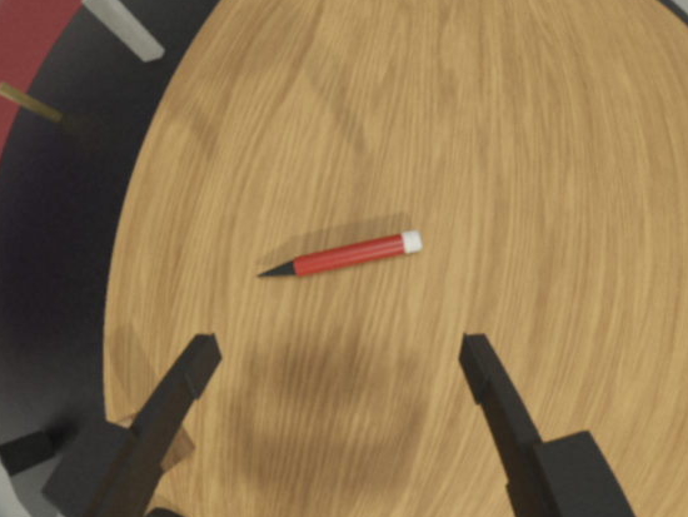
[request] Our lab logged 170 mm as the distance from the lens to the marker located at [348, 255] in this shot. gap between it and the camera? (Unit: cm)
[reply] The depth is 17 cm.
